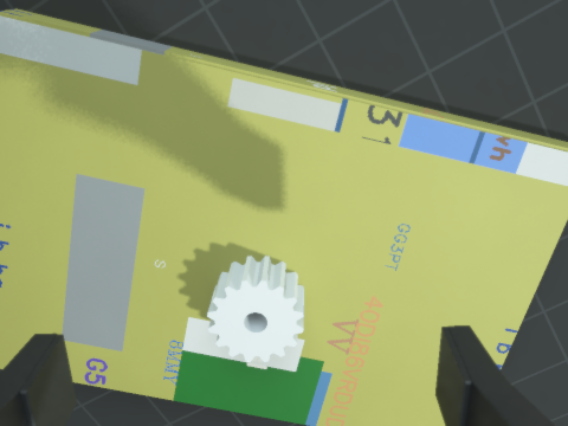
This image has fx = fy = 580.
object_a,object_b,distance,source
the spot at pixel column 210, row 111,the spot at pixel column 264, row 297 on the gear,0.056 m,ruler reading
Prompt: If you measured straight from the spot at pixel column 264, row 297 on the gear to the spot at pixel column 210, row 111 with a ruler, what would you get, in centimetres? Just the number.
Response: 5.6

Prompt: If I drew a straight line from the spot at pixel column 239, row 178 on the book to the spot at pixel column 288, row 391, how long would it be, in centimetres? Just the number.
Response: 8

